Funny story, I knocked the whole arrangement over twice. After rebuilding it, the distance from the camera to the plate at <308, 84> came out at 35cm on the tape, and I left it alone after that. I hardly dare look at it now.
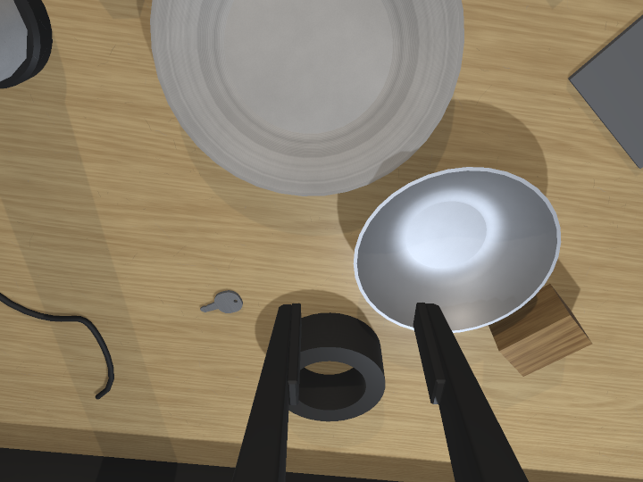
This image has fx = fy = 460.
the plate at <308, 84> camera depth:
35cm.
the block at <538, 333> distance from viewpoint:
43.4cm.
